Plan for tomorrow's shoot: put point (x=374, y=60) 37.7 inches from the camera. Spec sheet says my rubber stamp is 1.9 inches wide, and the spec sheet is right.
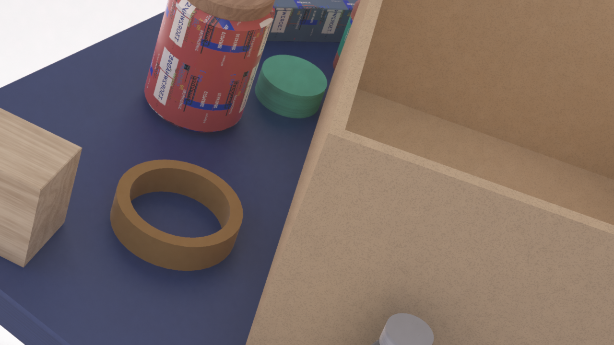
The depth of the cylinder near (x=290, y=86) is 45.3 inches.
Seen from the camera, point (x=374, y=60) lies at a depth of 47.1 inches.
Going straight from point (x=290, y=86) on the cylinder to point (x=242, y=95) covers 2.7 inches.
